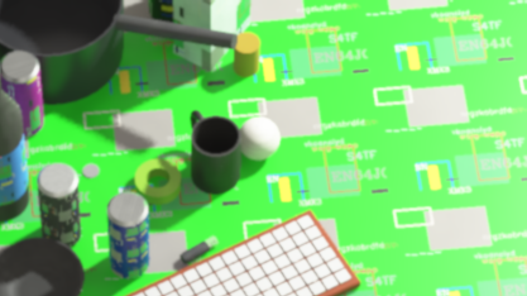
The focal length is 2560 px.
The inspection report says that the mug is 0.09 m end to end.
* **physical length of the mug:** 0.09 m
